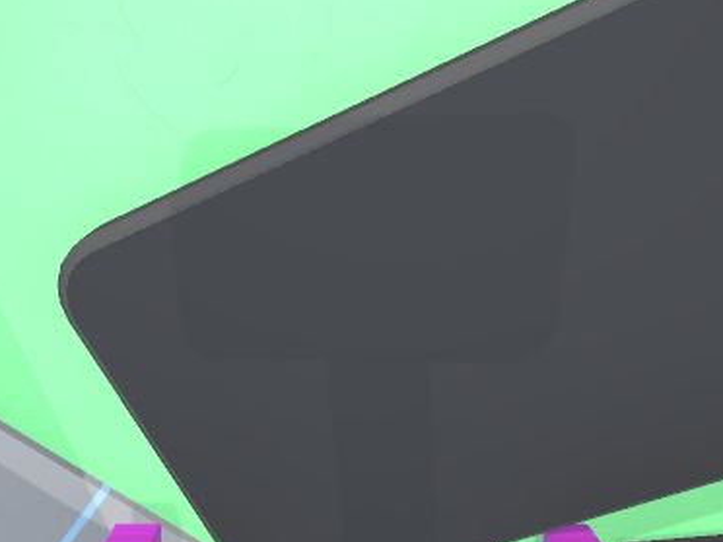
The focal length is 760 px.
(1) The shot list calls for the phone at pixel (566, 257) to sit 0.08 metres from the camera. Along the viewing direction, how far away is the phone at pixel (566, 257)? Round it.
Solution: Maybe 0.1 metres.
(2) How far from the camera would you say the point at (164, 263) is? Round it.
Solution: 0.1 metres, roughly.
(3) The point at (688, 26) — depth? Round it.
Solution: About 0.09 metres.
